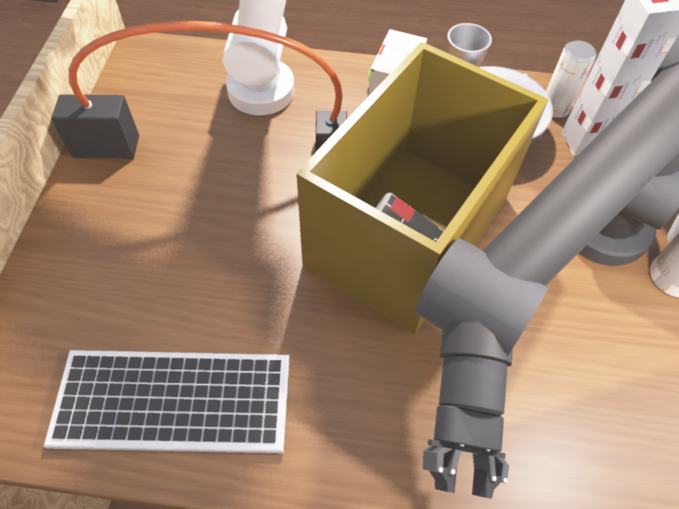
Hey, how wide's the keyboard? Around 13.1 centimetres.
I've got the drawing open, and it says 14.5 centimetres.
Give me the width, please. 14.5 centimetres.
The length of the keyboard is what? Around 33.2 centimetres.
